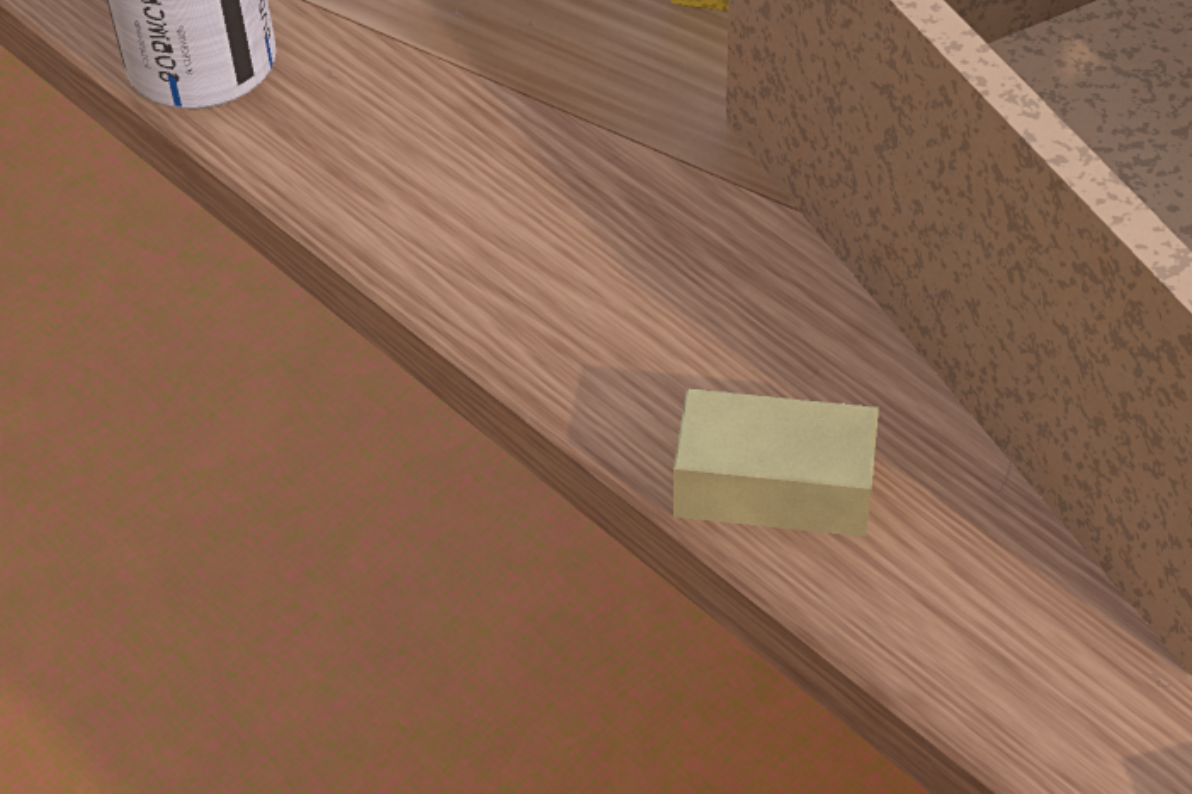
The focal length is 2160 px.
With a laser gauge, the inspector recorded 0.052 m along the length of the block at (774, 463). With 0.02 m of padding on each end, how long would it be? 0.092 m.
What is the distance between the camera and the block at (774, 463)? 0.575 m.
